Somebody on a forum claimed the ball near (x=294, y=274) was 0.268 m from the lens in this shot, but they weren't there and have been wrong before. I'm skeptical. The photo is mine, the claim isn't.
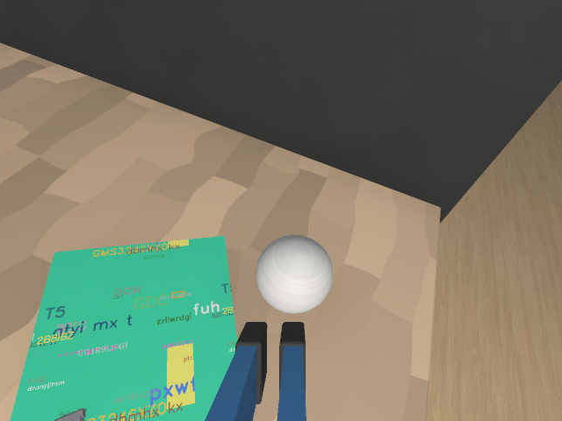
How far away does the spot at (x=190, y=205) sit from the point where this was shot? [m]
0.297 m

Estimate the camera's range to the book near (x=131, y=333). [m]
0.207 m

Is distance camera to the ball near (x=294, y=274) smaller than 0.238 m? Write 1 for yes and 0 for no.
1

